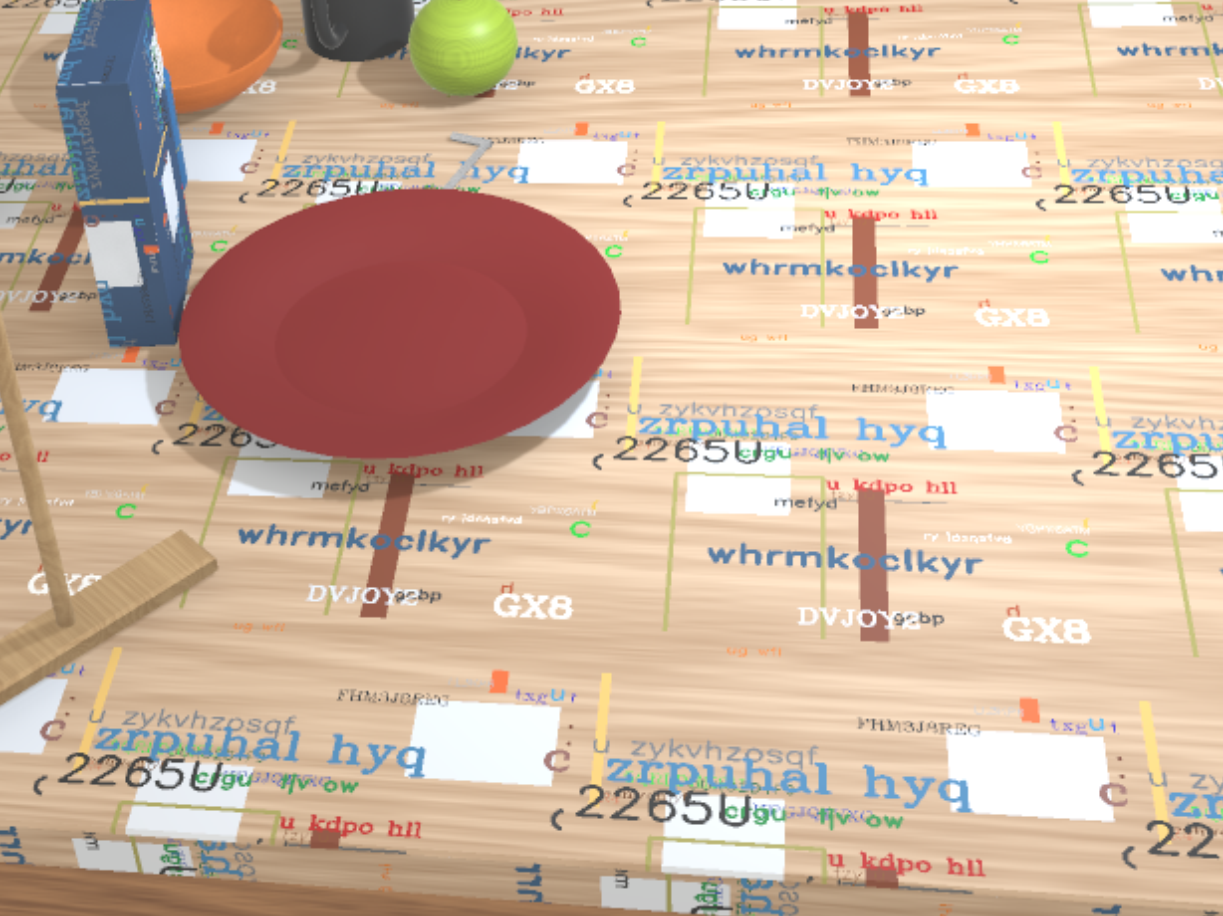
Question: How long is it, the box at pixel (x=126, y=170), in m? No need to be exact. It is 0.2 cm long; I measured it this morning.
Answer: That 0.2 cm doesn't fit this picture. I'd estimate 0.2 m.

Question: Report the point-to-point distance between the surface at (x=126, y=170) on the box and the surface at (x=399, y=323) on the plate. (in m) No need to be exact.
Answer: 0.2 m

